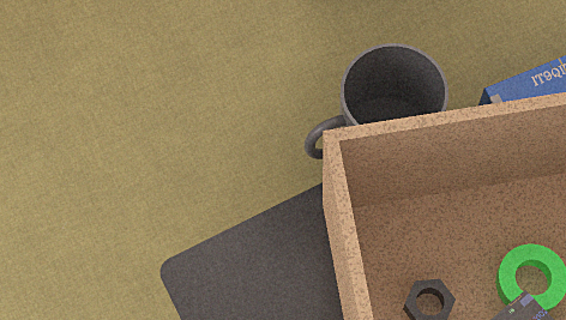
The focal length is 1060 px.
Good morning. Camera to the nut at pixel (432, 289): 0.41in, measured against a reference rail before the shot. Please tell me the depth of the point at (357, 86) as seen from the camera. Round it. 37in
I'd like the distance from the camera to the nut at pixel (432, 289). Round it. Roughly 36in. The 0.41in figure must have the wrong number or unit.
